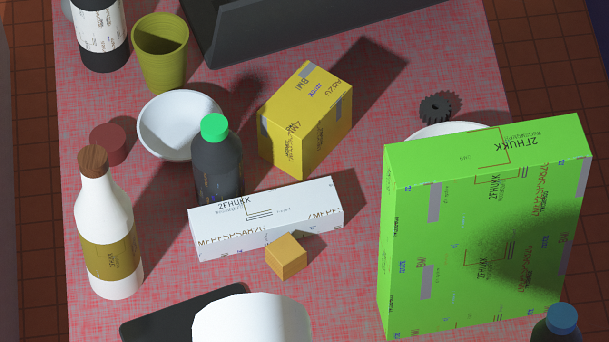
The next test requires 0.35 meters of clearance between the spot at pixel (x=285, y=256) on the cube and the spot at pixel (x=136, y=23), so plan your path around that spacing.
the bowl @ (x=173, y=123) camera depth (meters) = 1.94
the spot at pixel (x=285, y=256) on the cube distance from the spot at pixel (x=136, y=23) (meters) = 0.34
